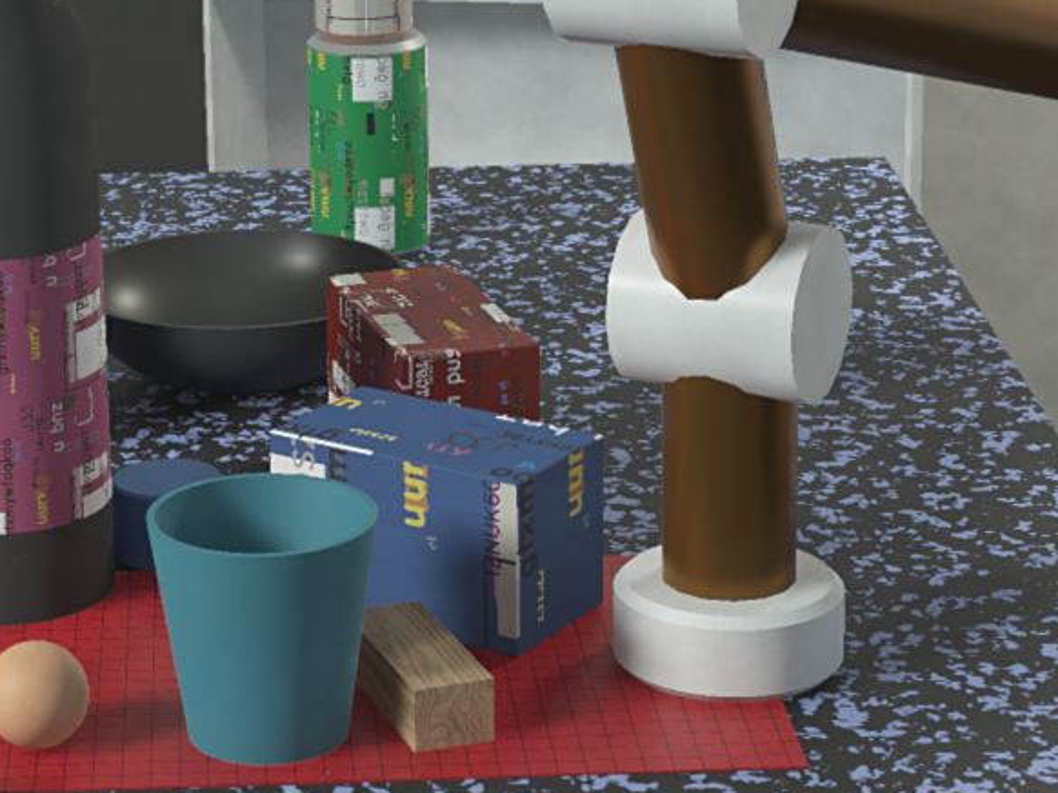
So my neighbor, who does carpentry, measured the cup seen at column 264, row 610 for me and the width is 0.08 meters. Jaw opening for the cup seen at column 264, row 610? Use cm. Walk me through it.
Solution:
Real size ~ 8.0 cm (your figure)
So the width is 8.0 cm.
